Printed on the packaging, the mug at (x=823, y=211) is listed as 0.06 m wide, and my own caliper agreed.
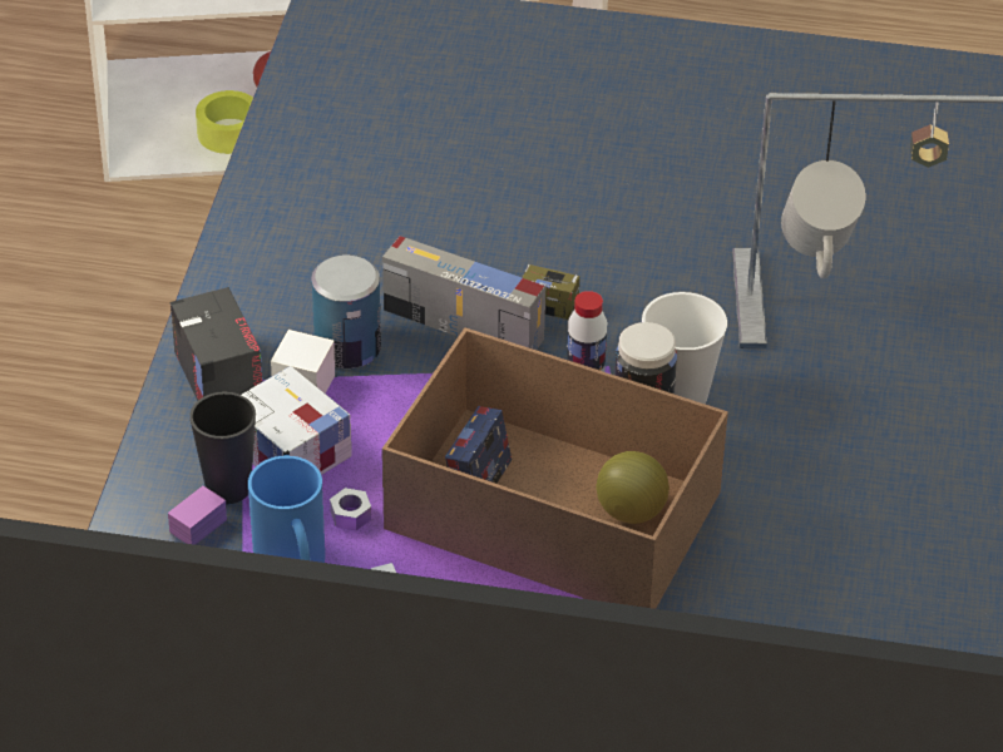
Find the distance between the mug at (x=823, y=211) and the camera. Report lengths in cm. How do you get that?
Real size = 6.0 cm (your figure)
Edges: (789, 199), (852, 230)
Size in pixels = √((852 - 789)² + (230 - 199)²) = 70 px
Focal length ≈ 2840 px
Depth = focal length × real size / size in pixels = 2840 × 6.0 / 70 = 243.4 cm
